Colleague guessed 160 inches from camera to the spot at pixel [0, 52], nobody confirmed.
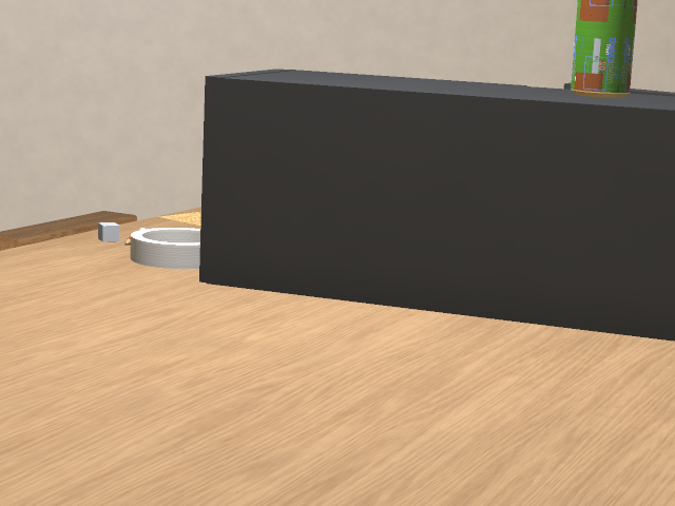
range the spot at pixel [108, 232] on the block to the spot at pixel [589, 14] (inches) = 22.1
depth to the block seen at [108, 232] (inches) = 58.2
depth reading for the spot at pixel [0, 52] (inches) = 162.5
